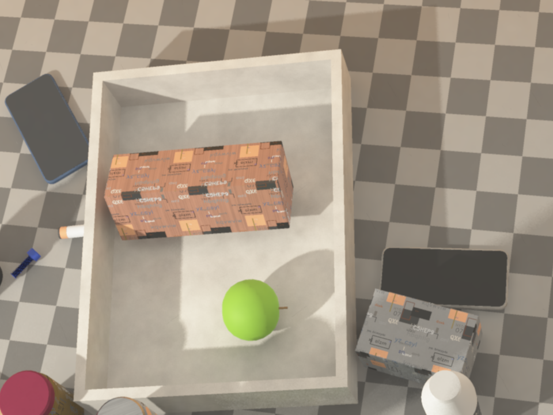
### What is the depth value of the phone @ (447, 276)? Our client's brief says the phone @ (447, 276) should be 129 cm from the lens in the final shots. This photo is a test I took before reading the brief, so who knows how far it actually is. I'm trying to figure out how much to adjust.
146 cm, roughly.

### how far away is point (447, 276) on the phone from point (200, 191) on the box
Close to 29 cm.

